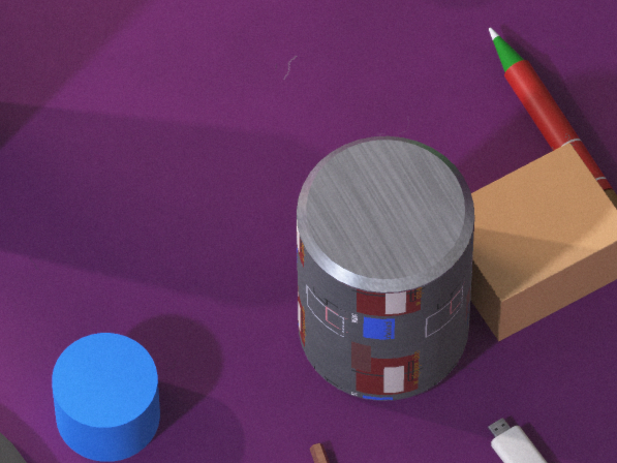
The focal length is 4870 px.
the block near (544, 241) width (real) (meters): 0.07
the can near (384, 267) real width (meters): 0.07
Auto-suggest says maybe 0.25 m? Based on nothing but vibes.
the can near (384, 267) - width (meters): 0.07
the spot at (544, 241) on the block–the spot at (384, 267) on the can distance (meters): 0.11
